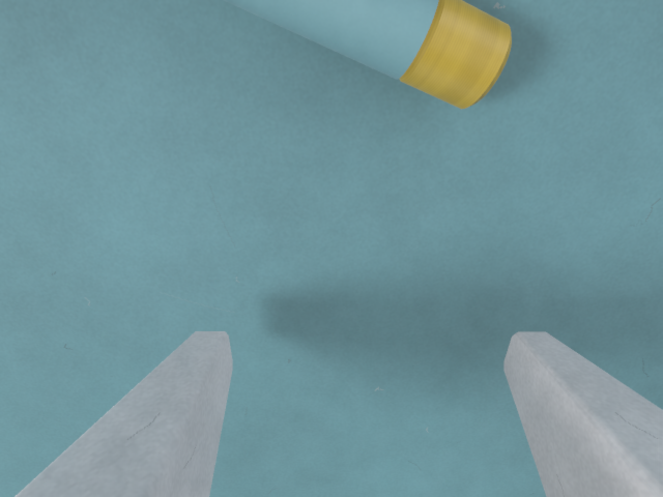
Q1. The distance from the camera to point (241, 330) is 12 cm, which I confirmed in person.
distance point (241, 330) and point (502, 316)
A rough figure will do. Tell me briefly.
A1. 7 cm

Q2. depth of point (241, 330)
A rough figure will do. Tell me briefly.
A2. 12 cm, as you mentioned.

